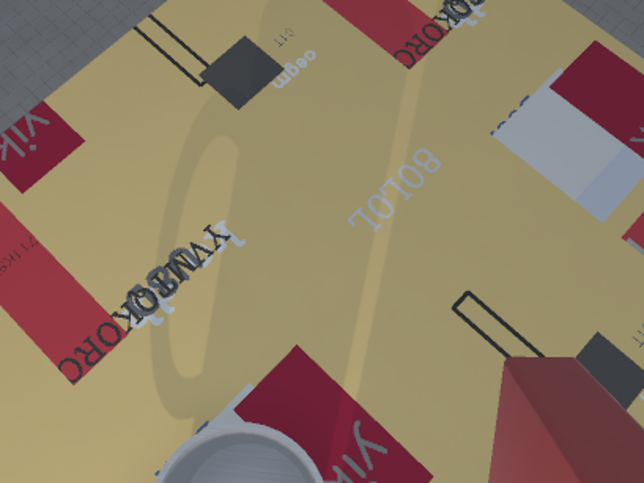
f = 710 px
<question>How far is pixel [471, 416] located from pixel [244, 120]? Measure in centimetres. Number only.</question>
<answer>25.5</answer>
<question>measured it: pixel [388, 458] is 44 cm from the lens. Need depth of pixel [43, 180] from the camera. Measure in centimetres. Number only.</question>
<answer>48.6</answer>
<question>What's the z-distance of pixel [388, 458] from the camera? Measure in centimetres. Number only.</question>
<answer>44</answer>
